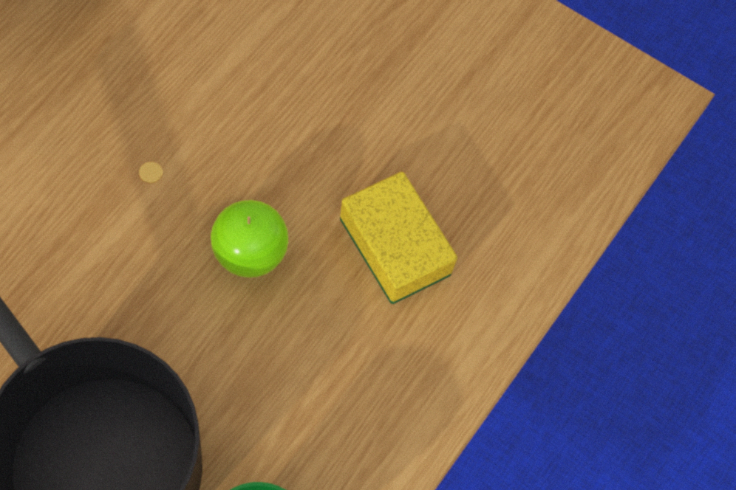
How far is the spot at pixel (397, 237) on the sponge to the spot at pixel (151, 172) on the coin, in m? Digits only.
0.246
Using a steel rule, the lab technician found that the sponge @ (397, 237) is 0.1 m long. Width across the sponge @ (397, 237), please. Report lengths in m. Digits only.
0.069
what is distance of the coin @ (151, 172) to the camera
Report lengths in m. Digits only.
1.044
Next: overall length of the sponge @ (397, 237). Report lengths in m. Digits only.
0.1
